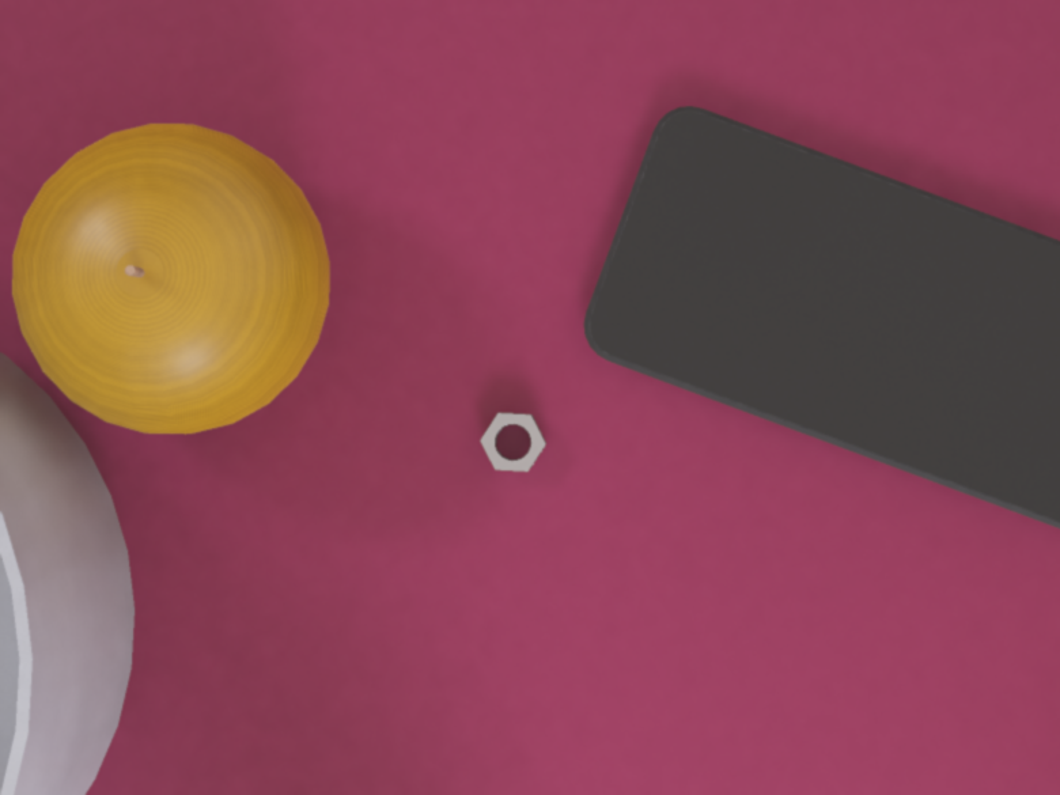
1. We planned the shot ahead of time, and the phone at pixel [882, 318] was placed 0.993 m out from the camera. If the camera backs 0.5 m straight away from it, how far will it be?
1.493 m
